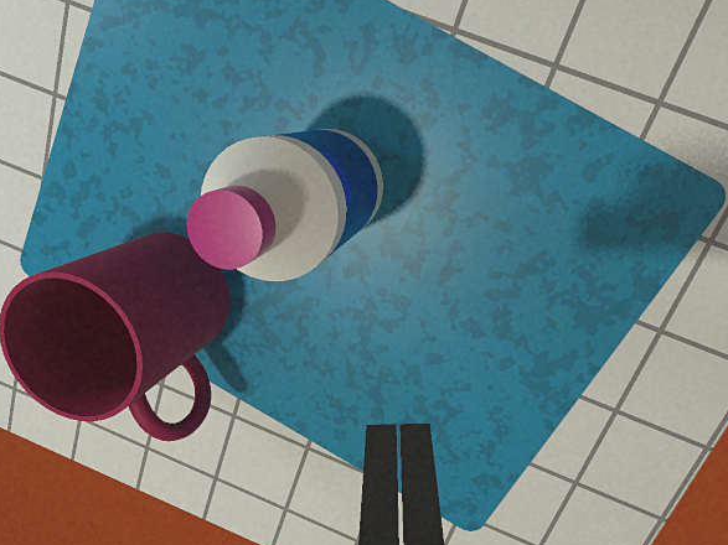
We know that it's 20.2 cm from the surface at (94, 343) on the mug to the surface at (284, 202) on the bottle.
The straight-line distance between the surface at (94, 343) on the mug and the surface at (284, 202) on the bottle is 20.2 cm.
